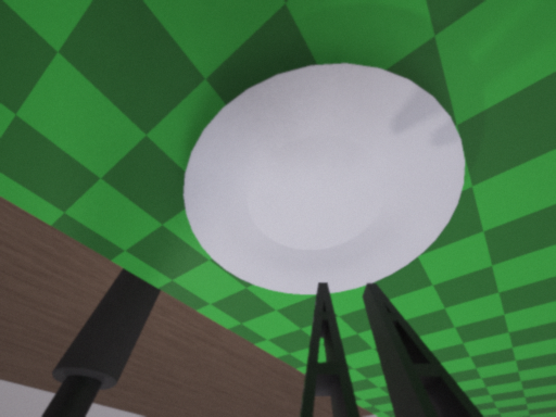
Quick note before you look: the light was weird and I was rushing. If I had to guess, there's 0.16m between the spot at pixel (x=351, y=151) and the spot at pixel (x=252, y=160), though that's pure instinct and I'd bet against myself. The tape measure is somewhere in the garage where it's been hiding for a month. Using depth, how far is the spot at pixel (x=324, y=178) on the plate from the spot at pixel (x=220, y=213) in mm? 77 mm
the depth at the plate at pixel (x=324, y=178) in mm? 156 mm
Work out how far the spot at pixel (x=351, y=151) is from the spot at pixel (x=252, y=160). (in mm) 63 mm
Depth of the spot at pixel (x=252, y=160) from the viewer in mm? 146 mm
